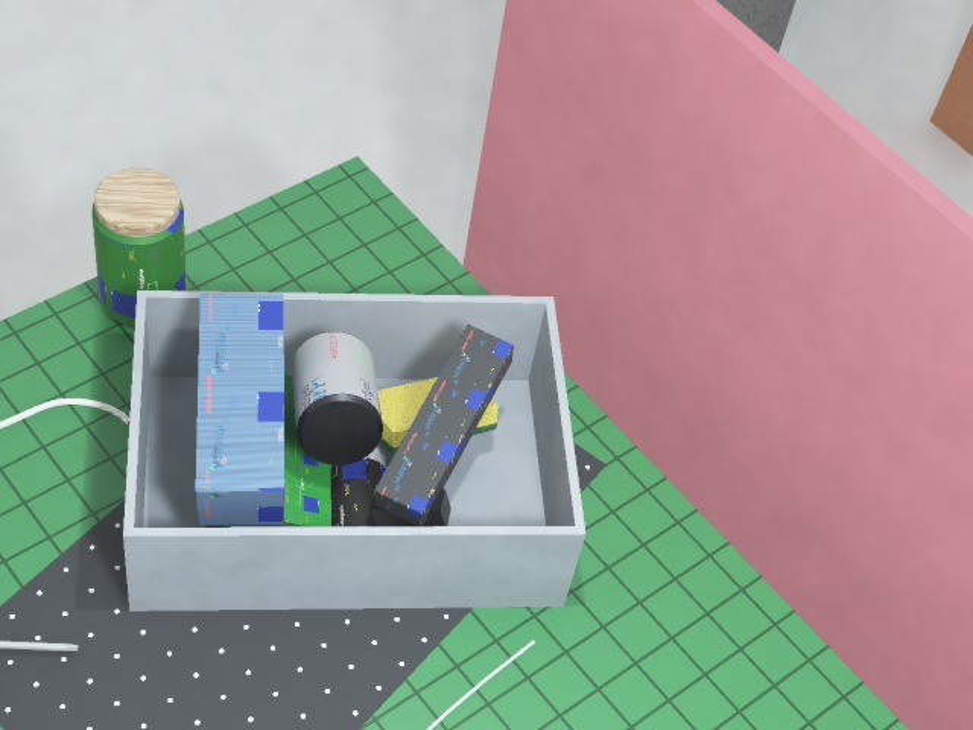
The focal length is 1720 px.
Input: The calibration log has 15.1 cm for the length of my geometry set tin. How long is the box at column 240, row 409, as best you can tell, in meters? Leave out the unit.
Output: 0.2
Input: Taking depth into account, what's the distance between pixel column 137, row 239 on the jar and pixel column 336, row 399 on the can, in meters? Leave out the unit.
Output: 0.27
